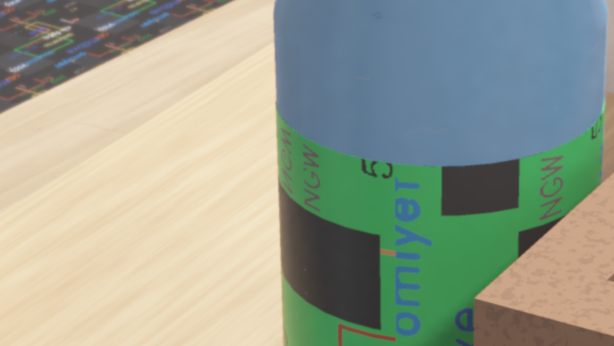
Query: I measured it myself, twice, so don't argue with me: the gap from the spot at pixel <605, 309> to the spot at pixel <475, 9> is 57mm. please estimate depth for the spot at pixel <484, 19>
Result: Approximately 329mm.
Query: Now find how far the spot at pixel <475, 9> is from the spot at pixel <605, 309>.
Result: 57mm.
